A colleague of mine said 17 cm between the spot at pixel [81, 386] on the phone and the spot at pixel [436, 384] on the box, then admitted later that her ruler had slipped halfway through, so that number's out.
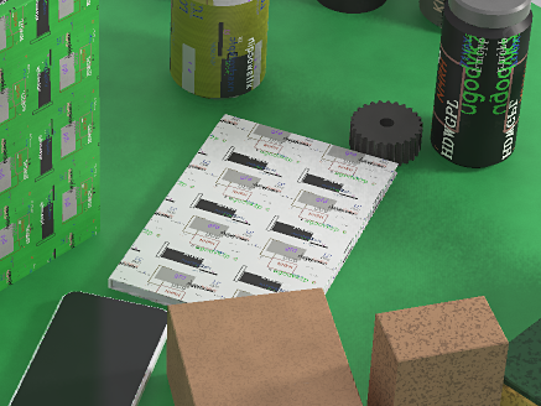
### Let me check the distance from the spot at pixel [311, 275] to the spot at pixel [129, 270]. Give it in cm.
approx. 12 cm

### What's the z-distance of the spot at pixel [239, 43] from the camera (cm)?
approx. 174 cm

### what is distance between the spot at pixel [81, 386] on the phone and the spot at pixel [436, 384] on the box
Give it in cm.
approx. 23 cm

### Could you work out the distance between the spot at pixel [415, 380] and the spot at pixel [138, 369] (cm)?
approx. 20 cm

